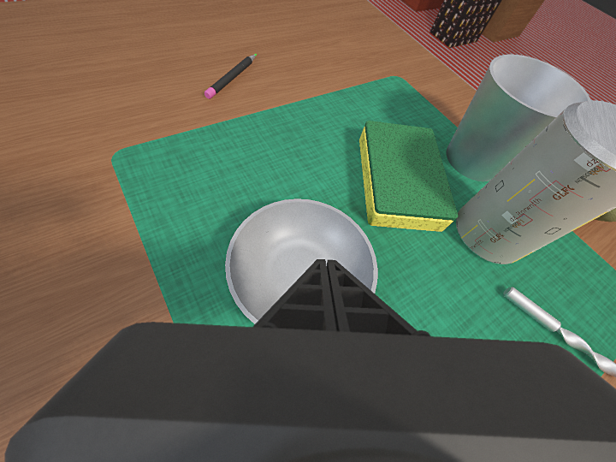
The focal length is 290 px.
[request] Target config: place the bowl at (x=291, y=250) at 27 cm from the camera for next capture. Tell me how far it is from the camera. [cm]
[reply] 23.2 cm
